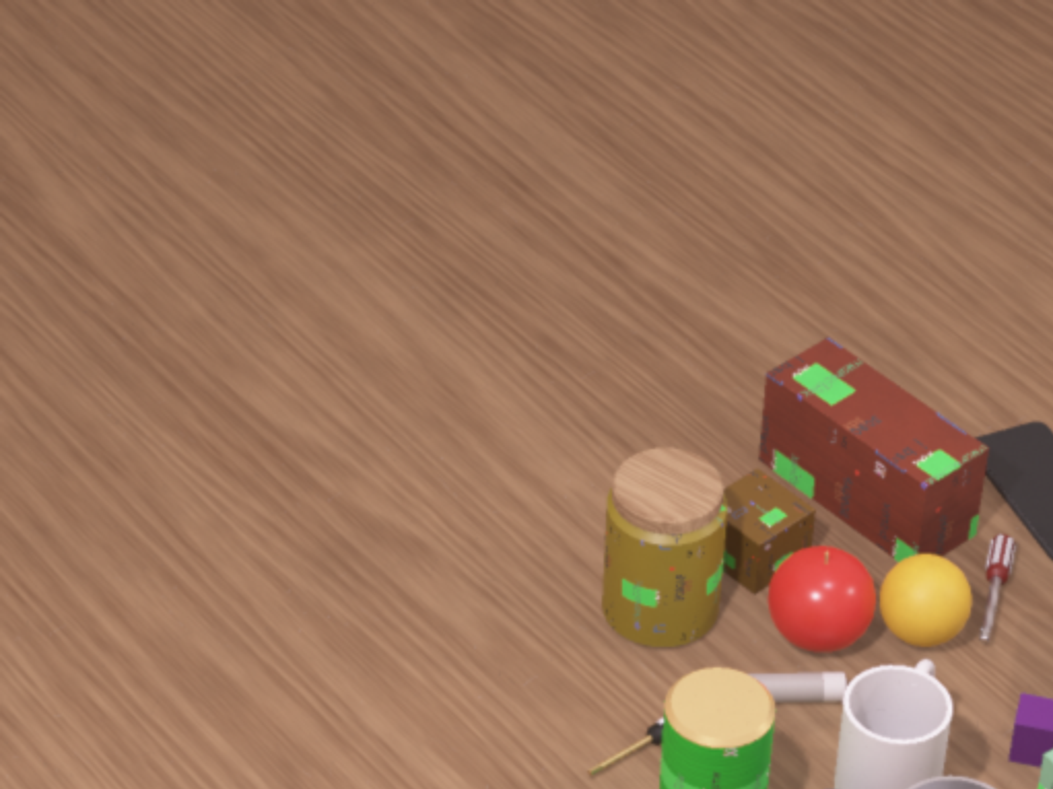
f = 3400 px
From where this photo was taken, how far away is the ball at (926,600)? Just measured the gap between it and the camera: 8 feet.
8 feet
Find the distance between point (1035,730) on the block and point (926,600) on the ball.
About 0.4 feet
